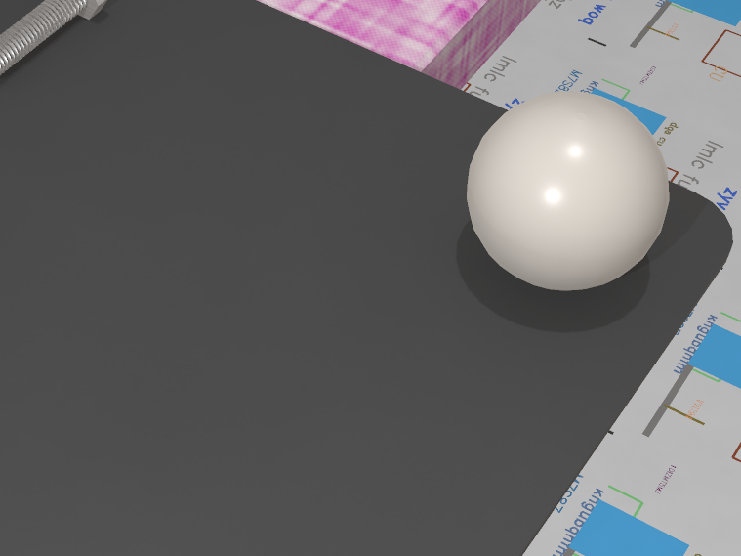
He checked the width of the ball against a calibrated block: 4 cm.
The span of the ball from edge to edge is 4 cm.
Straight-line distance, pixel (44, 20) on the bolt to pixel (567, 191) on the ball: 14 cm.
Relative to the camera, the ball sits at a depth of 33 cm.
